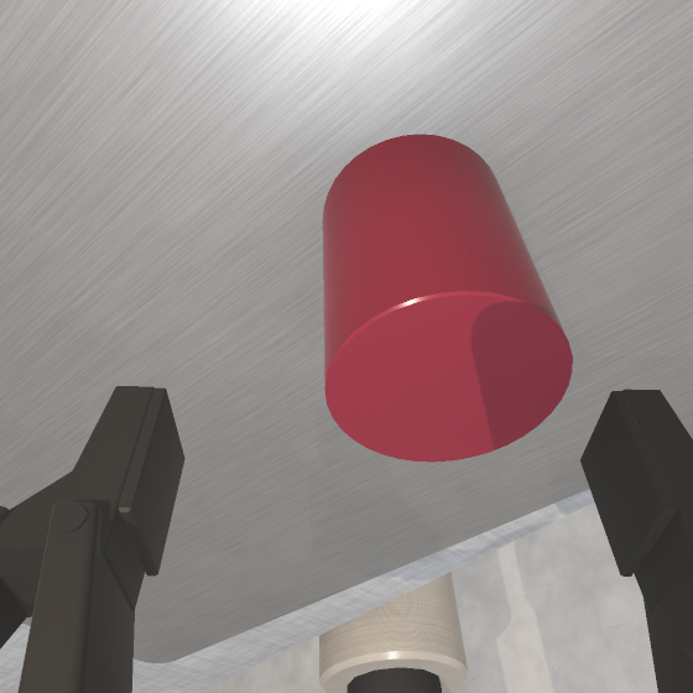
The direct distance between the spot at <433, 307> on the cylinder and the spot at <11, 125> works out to 113 mm.
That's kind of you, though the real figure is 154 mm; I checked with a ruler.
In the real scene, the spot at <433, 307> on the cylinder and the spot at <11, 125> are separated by 154 mm, point to point.
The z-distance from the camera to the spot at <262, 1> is 176 mm.
